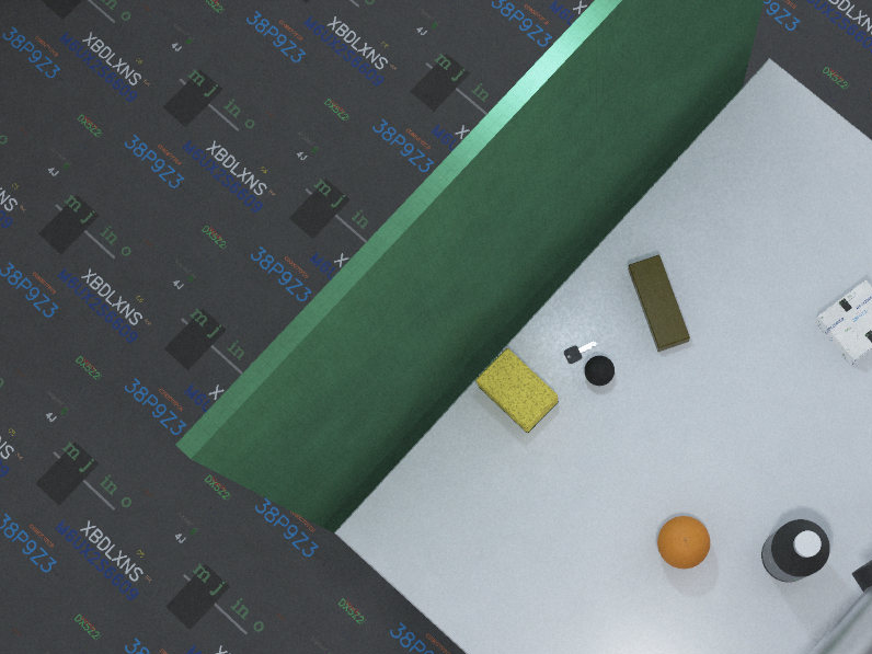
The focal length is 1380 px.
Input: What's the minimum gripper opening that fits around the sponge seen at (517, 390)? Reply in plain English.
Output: The span of the sponge seen at (517, 390) from edge to edge is 6 cm.
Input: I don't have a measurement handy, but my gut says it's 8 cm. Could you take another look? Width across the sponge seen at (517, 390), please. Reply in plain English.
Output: The width of the sponge seen at (517, 390) is 6 cm.
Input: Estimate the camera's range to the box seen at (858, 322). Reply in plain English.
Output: The depth of the box seen at (858, 322) is 180 cm.
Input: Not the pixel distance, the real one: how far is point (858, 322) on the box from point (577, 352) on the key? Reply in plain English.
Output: Measured point to point, point (858, 322) on the box and point (577, 352) on the key are 37 cm apart.
